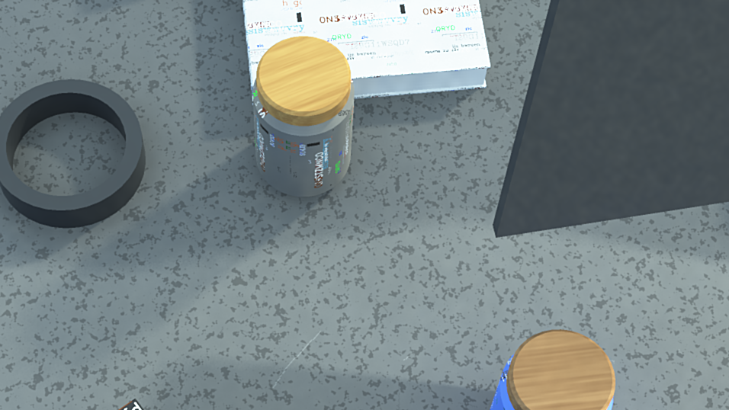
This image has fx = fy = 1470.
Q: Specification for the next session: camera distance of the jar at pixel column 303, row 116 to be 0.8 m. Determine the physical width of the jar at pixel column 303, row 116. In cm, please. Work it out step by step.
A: Depth ≈ 87.6 cm
Endpoints: (254, 116), (352, 116)
Size in pixels = 352 − 254 = 98 px
Real size = depth × size in pixels / focal length = 87.6 × 98 / 1470 = 5.8 cm
